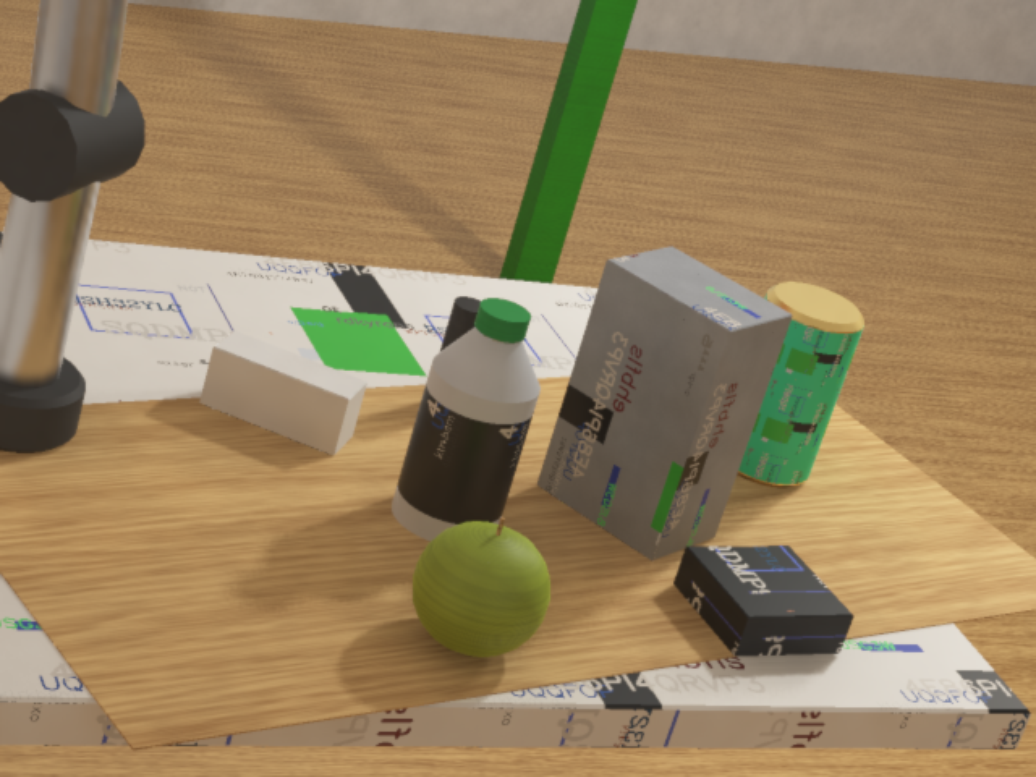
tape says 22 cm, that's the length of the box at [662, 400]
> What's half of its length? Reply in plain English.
It works out to 11 cm.
